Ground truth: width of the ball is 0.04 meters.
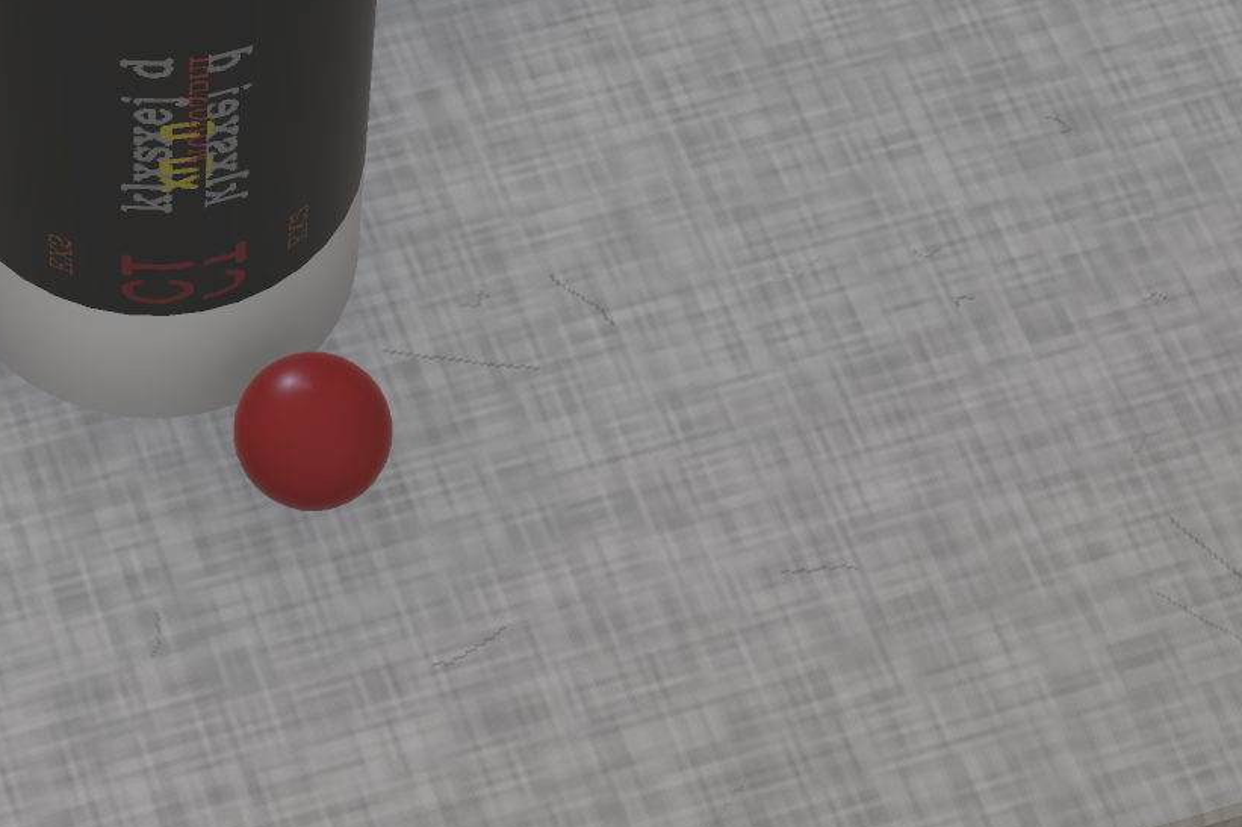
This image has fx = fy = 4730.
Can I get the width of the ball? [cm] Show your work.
True size = 4.0 cm, as given
Answer: 4.0 cm
